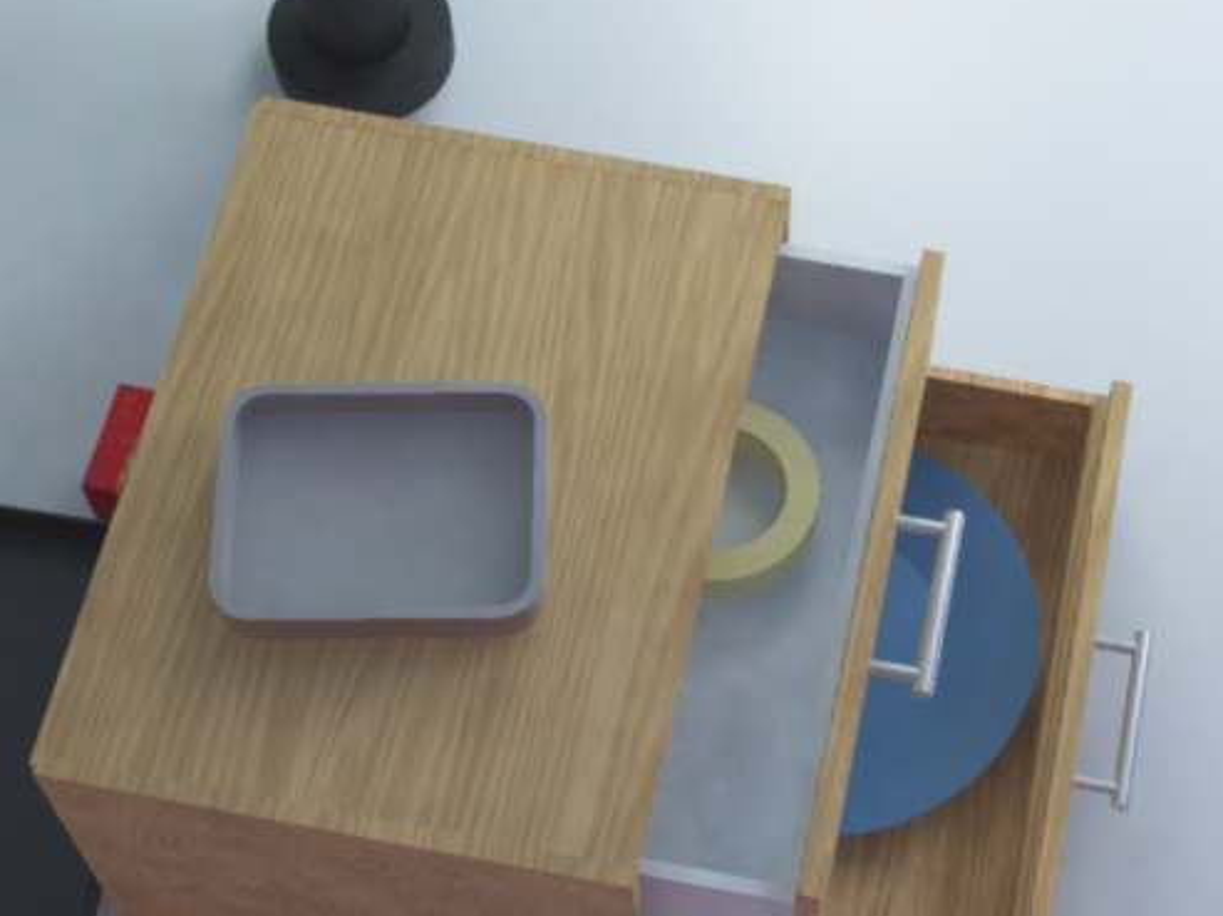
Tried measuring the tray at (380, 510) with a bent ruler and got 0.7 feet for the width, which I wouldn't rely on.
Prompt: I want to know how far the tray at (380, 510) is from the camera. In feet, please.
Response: 4.6

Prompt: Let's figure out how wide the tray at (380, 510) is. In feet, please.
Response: 0.5

